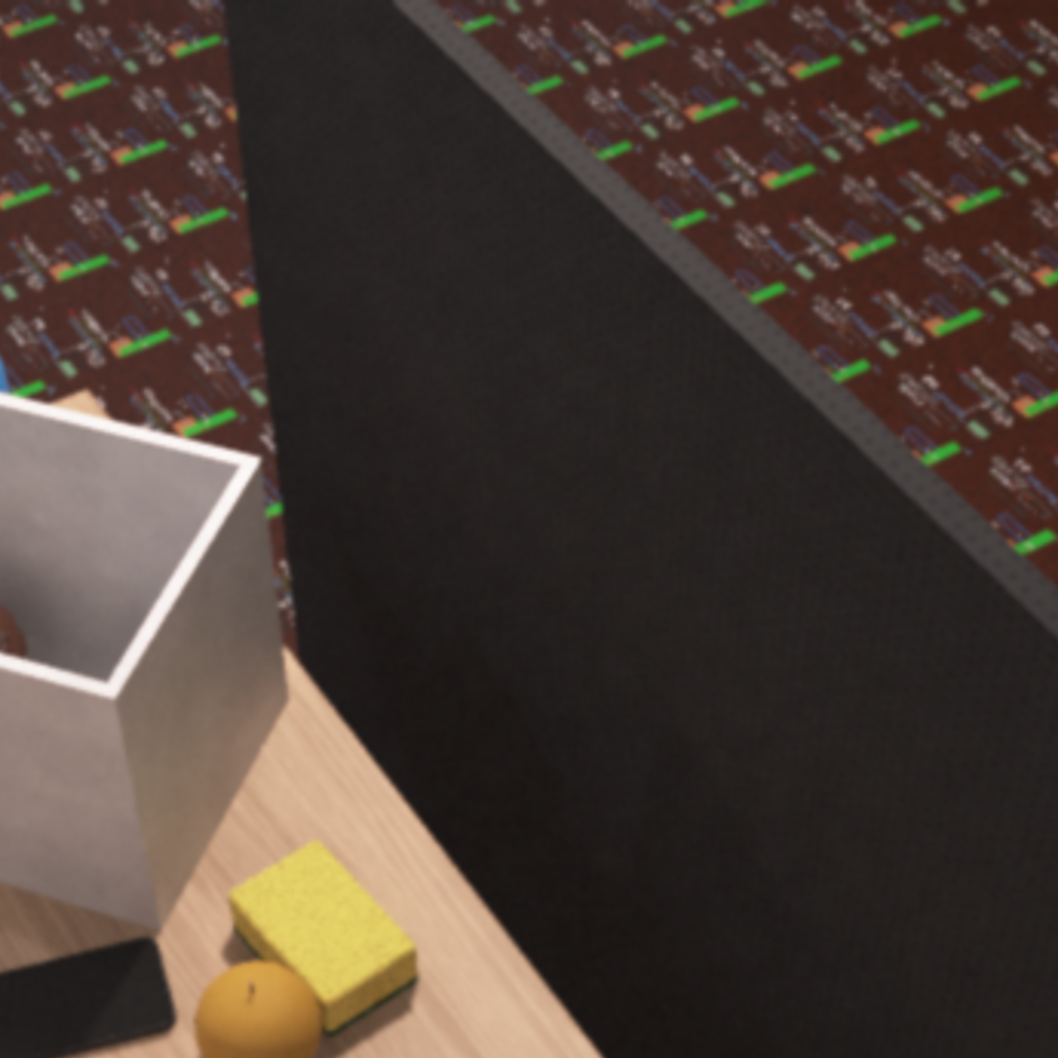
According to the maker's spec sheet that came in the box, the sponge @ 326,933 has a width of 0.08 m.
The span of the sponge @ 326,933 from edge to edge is 0.08 m.
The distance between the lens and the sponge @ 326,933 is 1.81 m.
